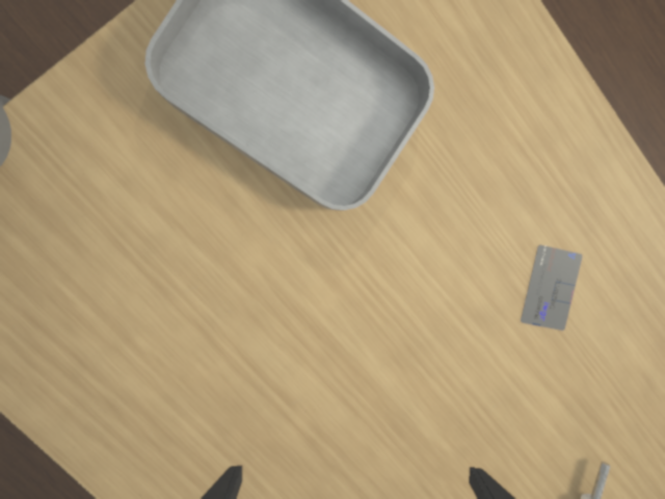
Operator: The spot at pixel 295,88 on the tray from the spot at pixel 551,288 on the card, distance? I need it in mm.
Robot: 337 mm
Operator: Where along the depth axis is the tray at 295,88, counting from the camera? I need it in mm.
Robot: 396 mm
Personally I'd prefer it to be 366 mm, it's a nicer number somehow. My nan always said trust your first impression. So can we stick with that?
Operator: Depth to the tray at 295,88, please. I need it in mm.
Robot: 396 mm
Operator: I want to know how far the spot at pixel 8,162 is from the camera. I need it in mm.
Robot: 369 mm
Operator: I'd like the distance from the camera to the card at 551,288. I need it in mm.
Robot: 454 mm
